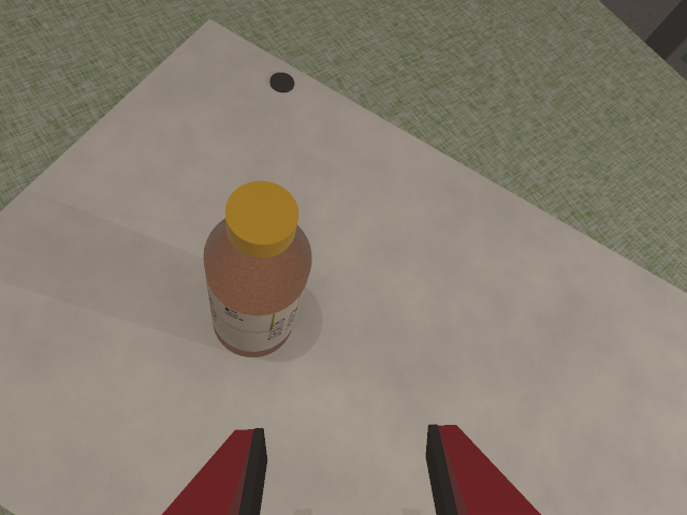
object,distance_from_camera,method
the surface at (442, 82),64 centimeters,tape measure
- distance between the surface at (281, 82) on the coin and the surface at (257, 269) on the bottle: 34 centimeters
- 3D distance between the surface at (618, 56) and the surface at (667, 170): 19 centimeters
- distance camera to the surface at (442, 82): 64 centimeters
